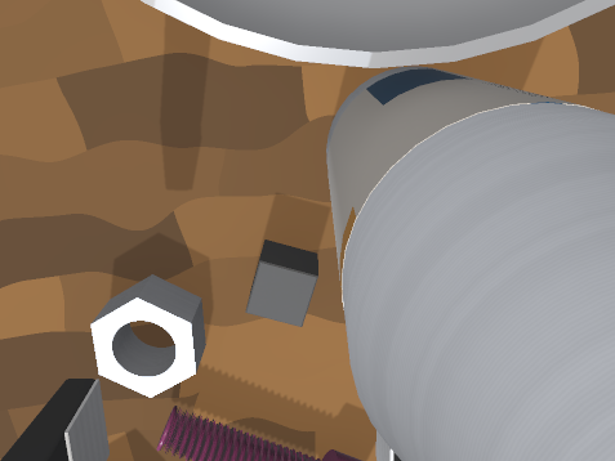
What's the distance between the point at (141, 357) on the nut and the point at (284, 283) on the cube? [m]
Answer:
About 0.061 metres, straight-line.
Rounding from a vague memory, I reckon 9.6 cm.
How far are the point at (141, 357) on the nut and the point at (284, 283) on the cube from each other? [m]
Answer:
It comes to 0.061 metres.
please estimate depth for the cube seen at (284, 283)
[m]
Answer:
About 0.16 metres.
